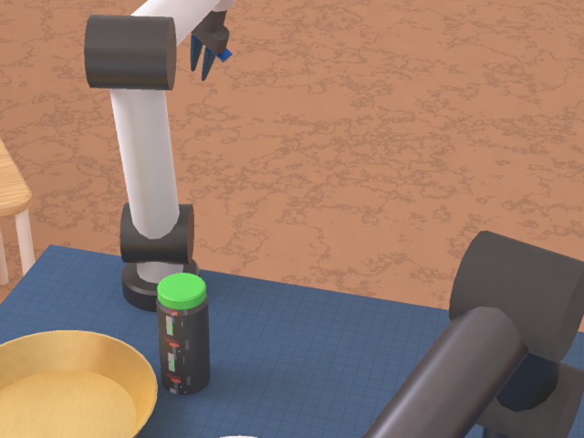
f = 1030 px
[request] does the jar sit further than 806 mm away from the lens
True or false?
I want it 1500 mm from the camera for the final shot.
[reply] true
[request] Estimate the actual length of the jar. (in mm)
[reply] 150 mm
